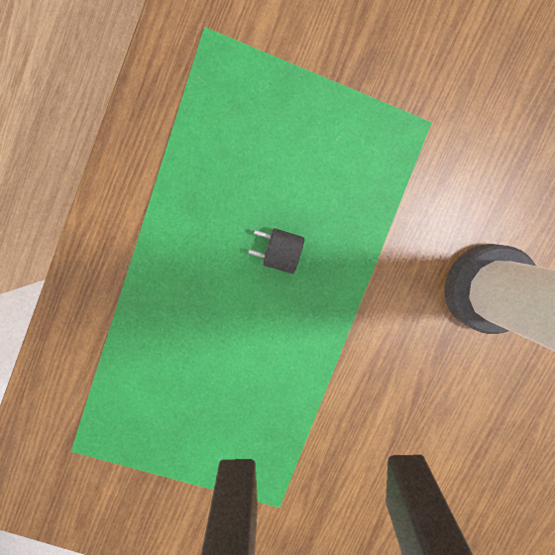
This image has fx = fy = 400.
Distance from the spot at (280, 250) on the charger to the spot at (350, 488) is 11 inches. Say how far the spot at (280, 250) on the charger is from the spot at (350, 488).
11 inches
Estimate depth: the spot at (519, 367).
17.1 inches
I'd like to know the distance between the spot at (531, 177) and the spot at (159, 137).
14.5 inches
